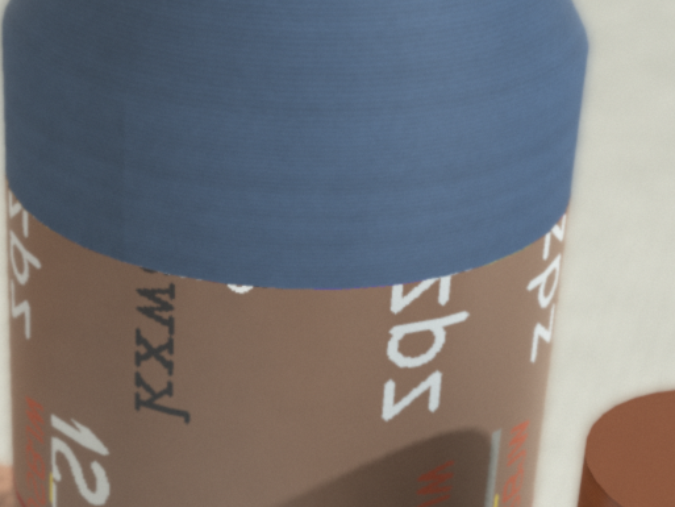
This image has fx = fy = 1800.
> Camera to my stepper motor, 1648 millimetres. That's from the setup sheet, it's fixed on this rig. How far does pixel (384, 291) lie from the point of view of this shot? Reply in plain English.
187 millimetres.
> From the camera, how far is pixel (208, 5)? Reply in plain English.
The camera is 179 millimetres from pixel (208, 5).
